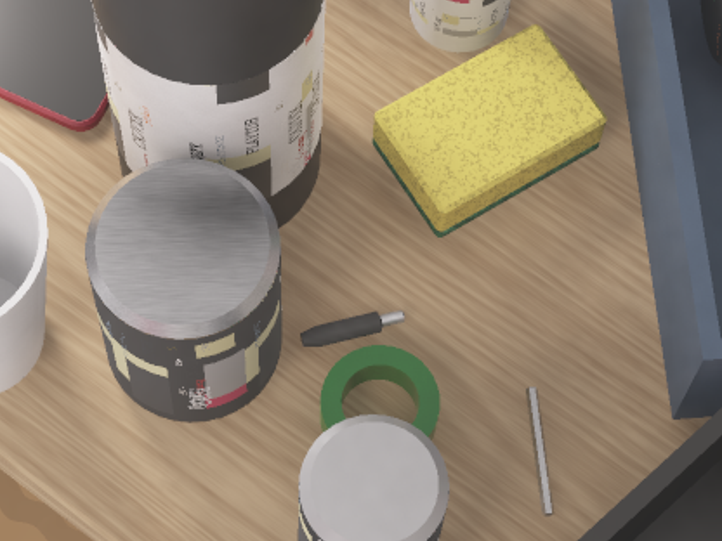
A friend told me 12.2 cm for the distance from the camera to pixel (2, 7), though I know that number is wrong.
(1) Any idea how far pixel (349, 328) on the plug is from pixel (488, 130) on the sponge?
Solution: Approx. 10.3 cm.
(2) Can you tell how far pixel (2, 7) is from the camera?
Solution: Approx. 98.4 cm.
